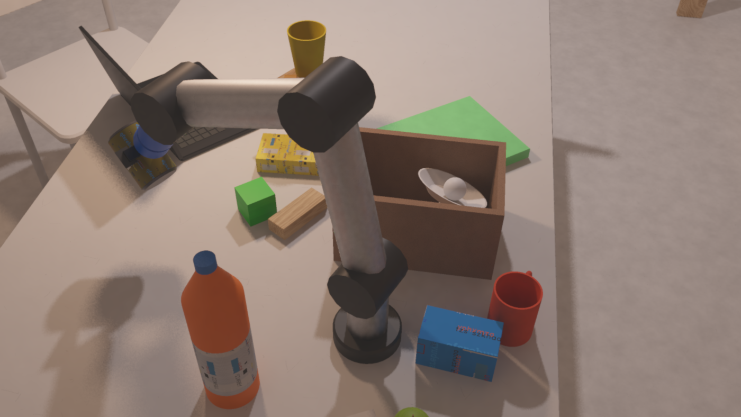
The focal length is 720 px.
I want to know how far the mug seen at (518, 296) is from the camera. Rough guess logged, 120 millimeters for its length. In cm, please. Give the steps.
Real size ≈ 12.7 cm
Endpoints: (506, 345), (522, 272)
Apparent size = sqrt((522 - 506)^2 + (345 - 272)^2) = 75 px
Depth = focal length * real size / apparent size = 720 * 12.7 / 75 = 121.9 cm
